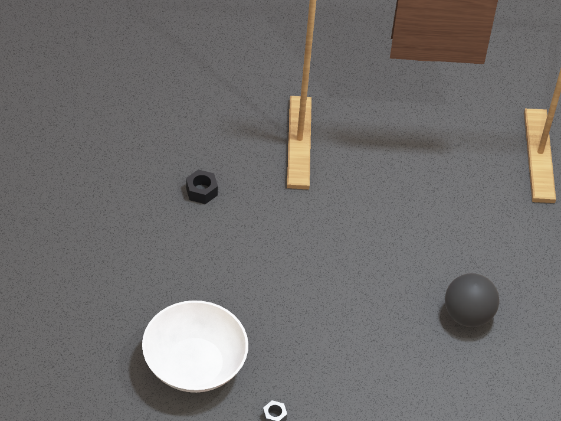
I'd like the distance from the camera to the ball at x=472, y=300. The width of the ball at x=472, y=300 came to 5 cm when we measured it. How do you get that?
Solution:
True size = 5.0 cm (your figure)
Endpoints: (445, 300), (498, 300)
Size in pixels = 498 − 445 = 53 px
Focal length ≈ 1560 px
Distance = focal length × true size / size in pixels = 1560 × 5.0 / 53 = 147.2 cm
